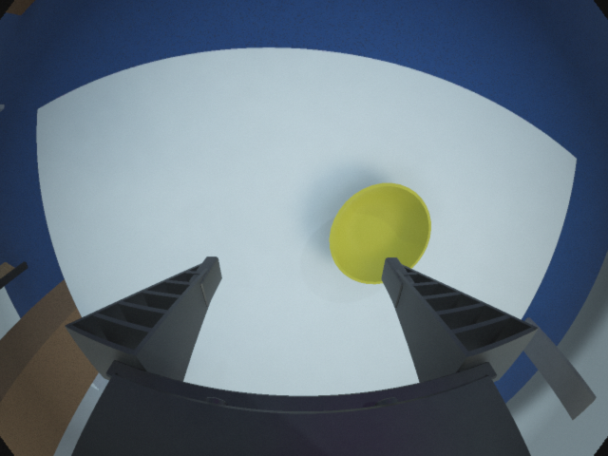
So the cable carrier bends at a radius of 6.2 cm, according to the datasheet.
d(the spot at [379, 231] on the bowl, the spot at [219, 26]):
93.4 cm.
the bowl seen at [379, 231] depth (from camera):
22.9 cm.
